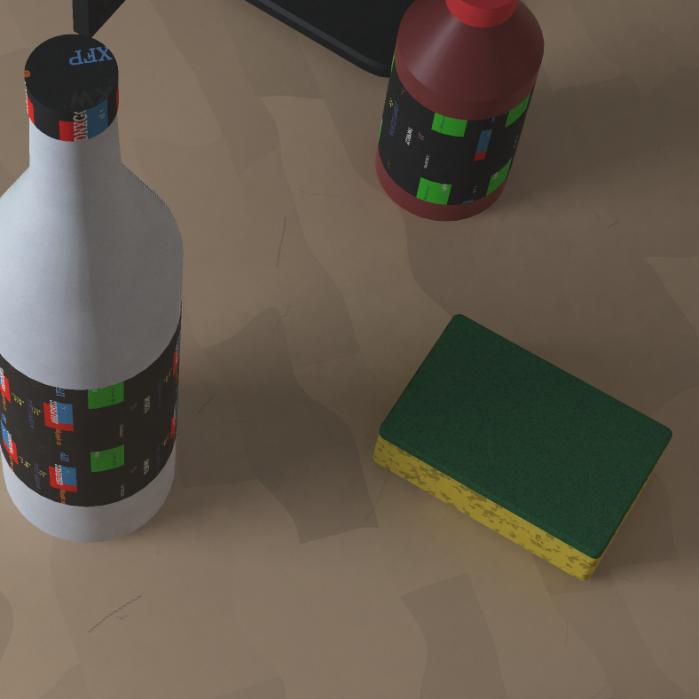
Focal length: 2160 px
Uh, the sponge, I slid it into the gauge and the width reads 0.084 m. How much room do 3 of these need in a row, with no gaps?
0.252 m.
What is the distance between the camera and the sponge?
Roughly 1.034 m.
